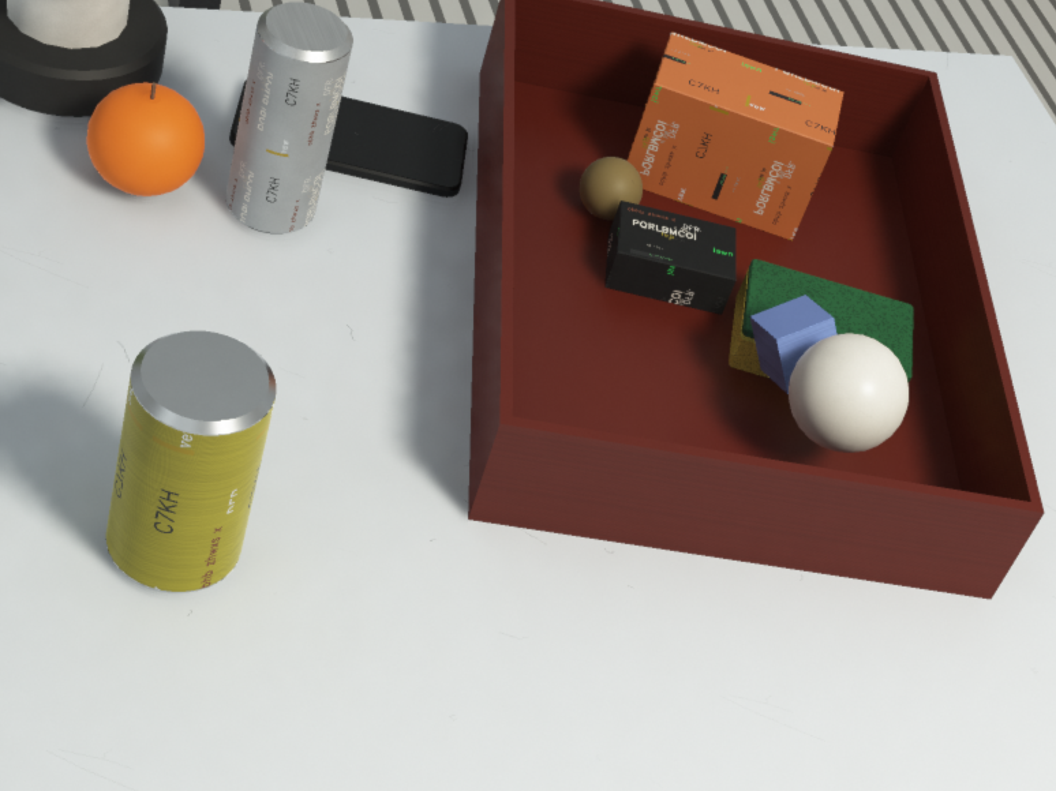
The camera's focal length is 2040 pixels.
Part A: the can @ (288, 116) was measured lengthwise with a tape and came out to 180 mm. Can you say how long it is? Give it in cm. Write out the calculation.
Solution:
Physical span ≈ 18.0 cm (given)
So the length is 18.0 cm.
